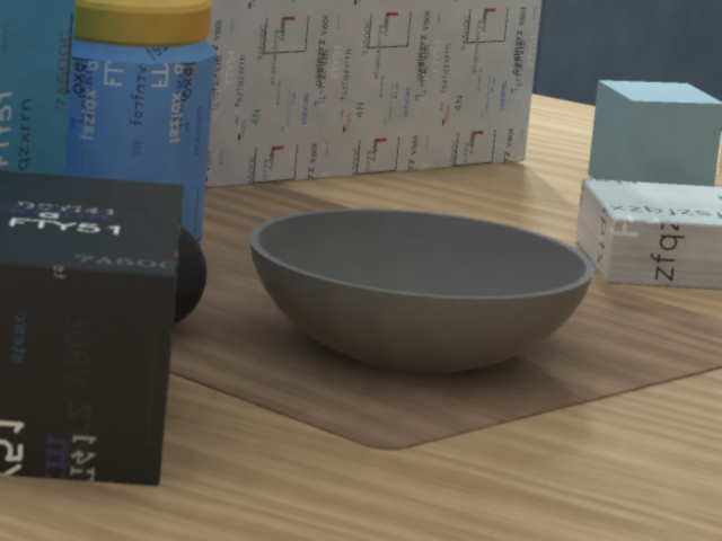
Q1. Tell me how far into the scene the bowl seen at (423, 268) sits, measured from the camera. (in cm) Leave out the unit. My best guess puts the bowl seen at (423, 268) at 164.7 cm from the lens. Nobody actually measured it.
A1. 107.3

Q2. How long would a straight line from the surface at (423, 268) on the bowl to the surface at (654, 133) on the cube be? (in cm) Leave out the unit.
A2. 25.7

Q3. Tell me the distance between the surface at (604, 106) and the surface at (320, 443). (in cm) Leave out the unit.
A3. 44.1

